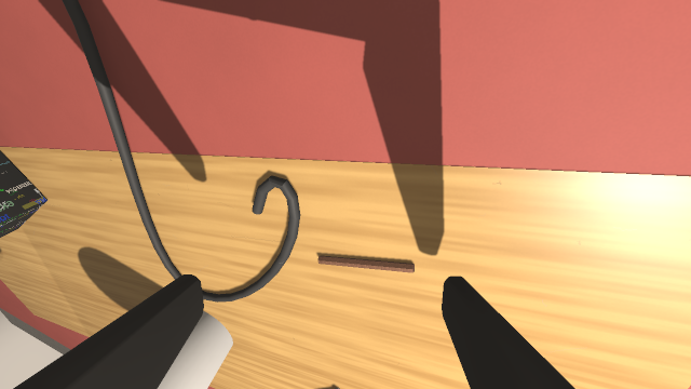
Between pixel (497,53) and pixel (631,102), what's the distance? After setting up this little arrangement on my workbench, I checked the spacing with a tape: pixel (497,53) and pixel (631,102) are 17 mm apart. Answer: 17 mm.
